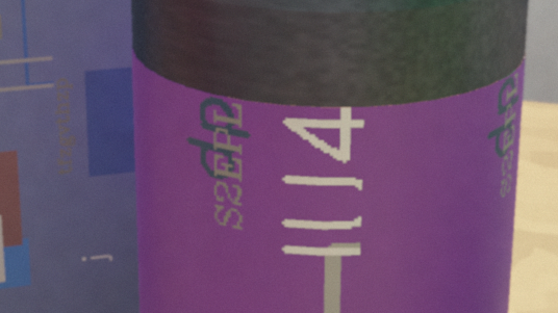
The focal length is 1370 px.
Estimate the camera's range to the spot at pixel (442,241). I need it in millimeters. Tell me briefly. Close to 183 mm.
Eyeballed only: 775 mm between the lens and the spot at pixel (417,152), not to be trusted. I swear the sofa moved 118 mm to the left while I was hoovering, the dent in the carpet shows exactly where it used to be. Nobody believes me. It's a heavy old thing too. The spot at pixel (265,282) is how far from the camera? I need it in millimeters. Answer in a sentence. I'd estimate 182 mm.
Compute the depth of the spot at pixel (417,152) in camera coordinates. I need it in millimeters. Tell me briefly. 176 mm from the camera.
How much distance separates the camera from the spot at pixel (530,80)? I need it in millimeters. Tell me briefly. 757 mm, roughly.
